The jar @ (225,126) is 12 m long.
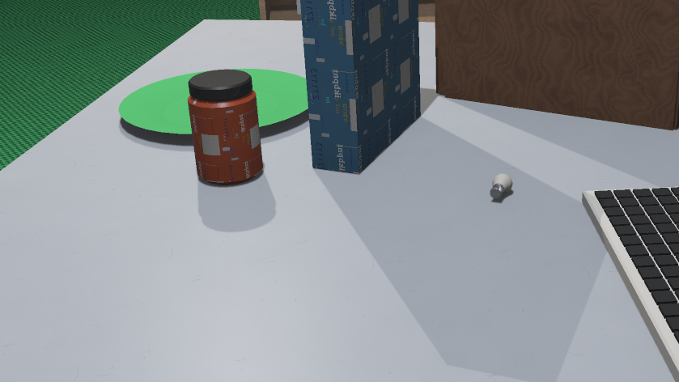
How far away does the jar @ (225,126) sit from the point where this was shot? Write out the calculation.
12 m can't be right, so I'll go by the picture.
Actual size ~ 12.2 cm
Edges: (219, 69), (230, 184)
Apparent size = sqrt((230 - 219)**2 + (184 - 69)**2) = 116 px
Focal length ~ 920 px
Distance = focal length * actual size / apparent size = 920 * 12.2 / 116 = 96.8 cm
